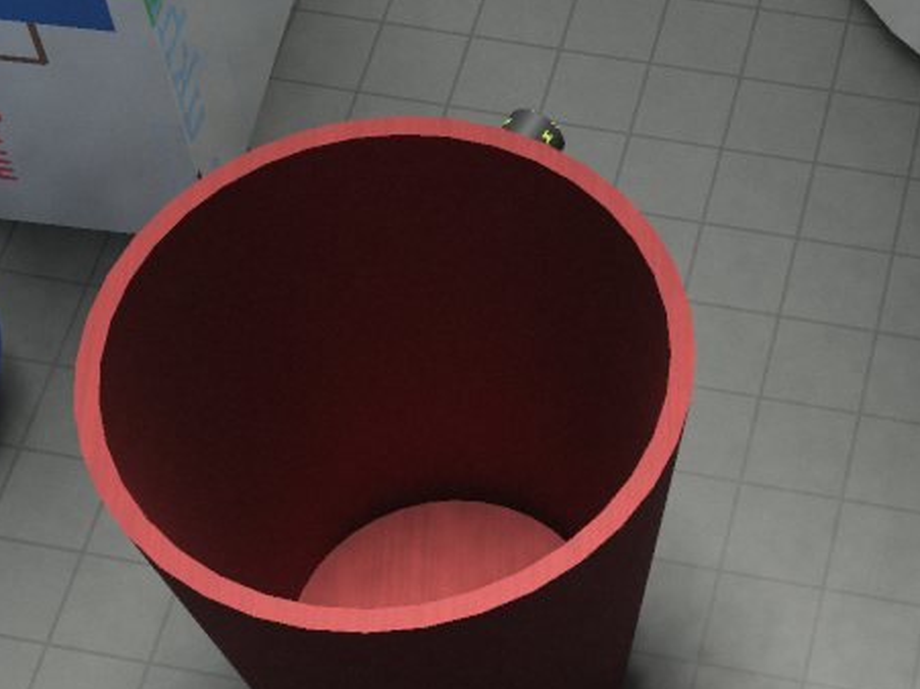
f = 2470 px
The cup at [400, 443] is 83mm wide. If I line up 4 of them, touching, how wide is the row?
332mm

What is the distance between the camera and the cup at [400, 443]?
414mm

